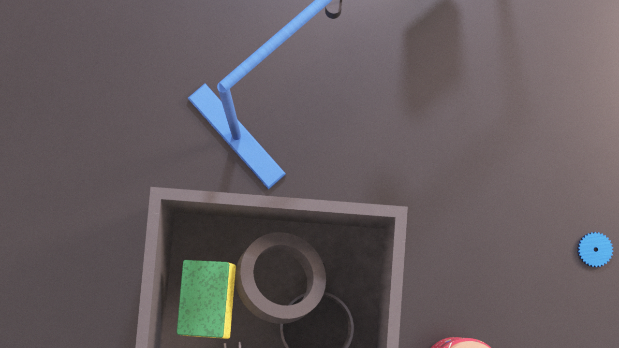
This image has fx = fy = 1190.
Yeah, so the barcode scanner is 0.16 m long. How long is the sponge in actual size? approx. 0.09 m
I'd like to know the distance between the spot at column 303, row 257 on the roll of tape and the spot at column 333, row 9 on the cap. approx. 0.31 m
